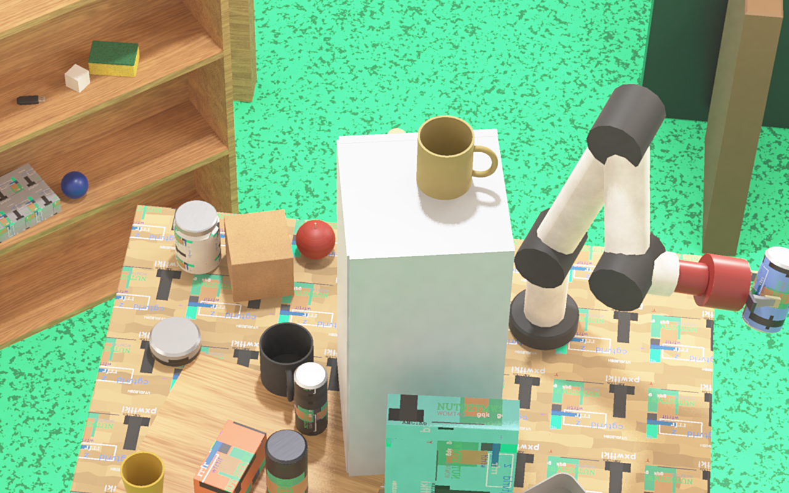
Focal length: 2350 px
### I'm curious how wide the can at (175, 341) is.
0.08 meters

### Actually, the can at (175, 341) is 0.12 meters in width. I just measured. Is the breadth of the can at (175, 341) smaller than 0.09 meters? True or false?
false

